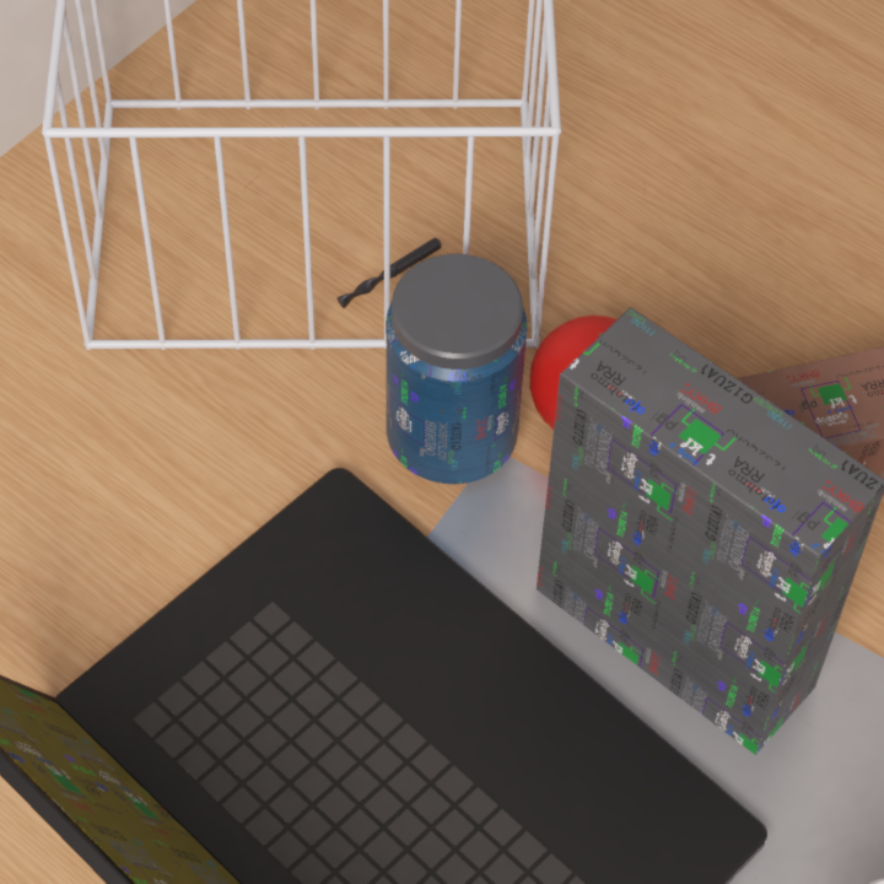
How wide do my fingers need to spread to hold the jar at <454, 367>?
Probably around 0.082m.
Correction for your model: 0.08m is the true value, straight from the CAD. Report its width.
0.08m, as you mentioned.
